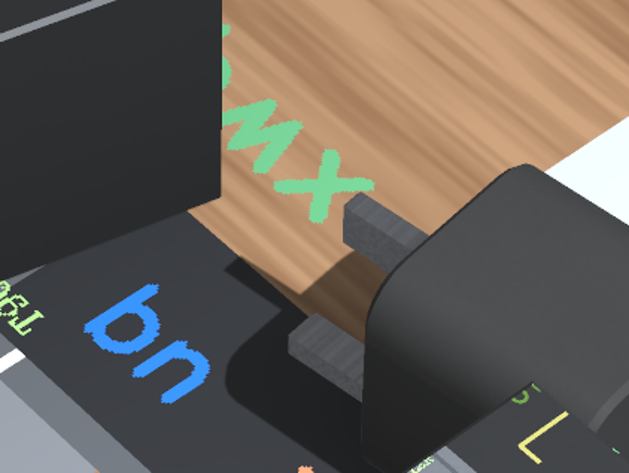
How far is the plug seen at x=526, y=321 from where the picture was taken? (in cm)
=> 58 cm, roughly.
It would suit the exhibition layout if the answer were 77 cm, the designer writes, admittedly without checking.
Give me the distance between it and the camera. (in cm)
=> Maybe 58 cm.
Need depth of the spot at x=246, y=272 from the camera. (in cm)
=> Around 64 cm.
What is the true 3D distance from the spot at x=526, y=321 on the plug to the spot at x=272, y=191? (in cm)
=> It comes to 9 cm.
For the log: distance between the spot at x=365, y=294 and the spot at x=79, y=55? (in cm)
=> Just about 6 cm.
